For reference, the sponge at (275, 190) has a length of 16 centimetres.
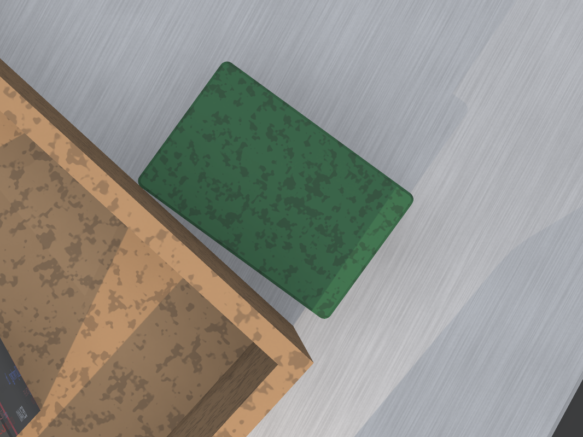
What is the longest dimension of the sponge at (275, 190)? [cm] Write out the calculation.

Actual size = 16.0 cm (your figure)
So the length is 16.0 cm.
